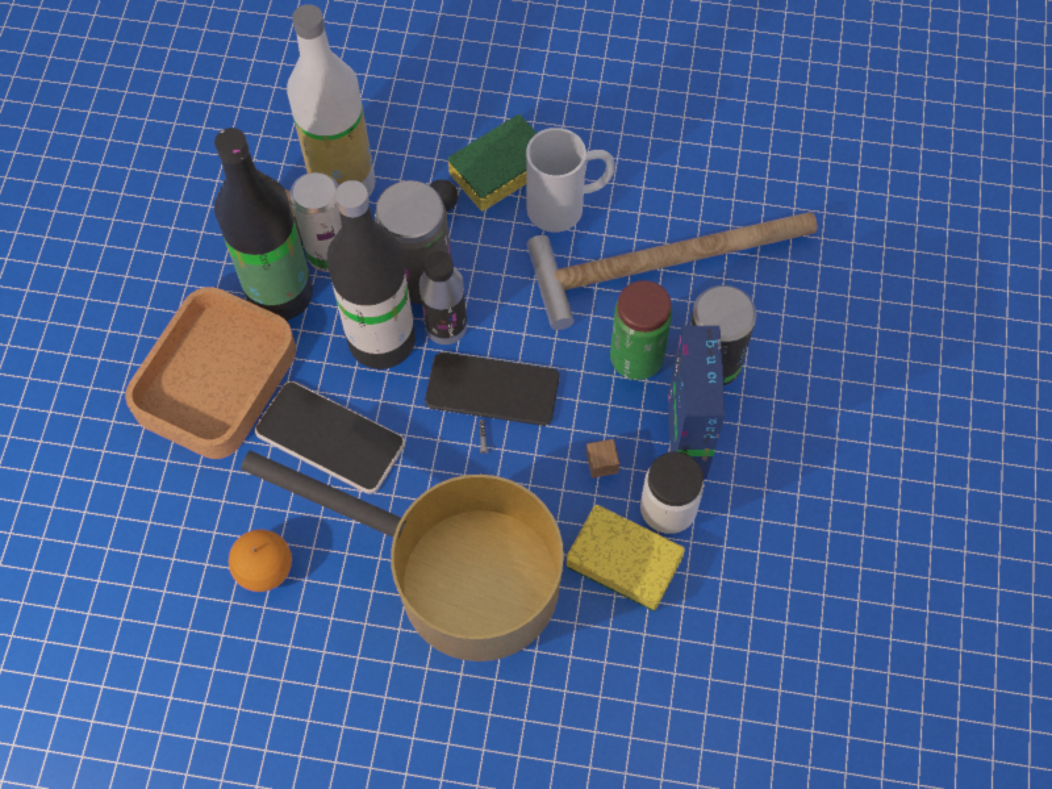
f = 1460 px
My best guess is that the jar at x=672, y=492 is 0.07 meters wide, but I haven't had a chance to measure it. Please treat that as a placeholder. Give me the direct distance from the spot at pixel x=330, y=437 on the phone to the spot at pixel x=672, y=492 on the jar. ~0.38 meters.
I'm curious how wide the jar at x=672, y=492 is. ~0.06 meters.
